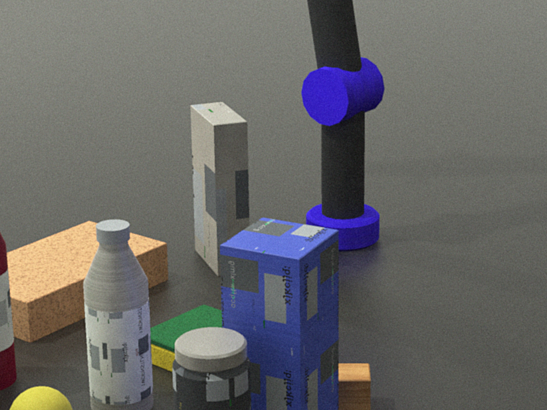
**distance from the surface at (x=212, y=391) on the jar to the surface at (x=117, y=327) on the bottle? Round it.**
around 7 in

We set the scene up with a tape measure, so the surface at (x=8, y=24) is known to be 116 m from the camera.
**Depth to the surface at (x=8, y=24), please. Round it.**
It looks closer to 116 in, so I'd double-check that 116 m.

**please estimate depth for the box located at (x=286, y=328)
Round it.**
around 46 in

